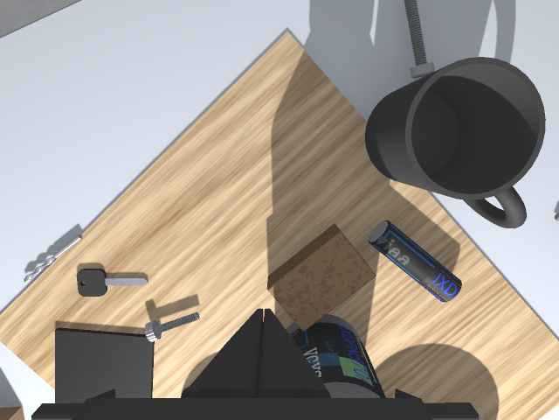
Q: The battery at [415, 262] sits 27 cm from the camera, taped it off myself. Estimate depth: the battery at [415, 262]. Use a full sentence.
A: The depth of the battery at [415, 262] is 27 cm.
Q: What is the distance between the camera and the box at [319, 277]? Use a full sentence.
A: In camera coordinates, the box at [319, 277] has a depth of 26.2 cm.
